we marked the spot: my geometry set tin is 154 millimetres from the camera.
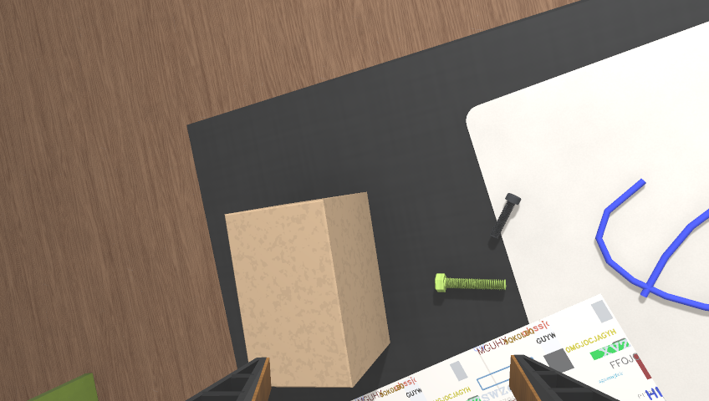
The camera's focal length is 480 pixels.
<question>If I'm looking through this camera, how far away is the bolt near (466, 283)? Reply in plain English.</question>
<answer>About 268 millimetres from the camera.</answer>
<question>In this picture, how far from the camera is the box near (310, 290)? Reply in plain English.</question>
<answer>The depth is 239 millimetres.</answer>
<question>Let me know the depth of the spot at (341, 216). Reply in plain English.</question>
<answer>251 millimetres.</answer>
